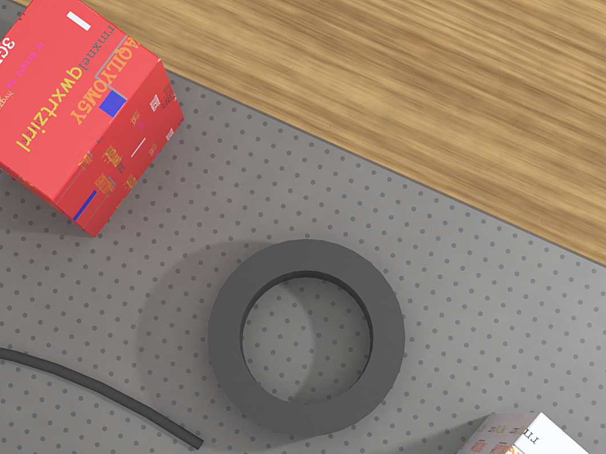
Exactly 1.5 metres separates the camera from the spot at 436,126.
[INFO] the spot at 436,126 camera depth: 1.5 metres.
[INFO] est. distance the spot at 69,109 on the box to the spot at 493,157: 0.84 metres.
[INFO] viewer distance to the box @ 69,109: 0.701 metres.
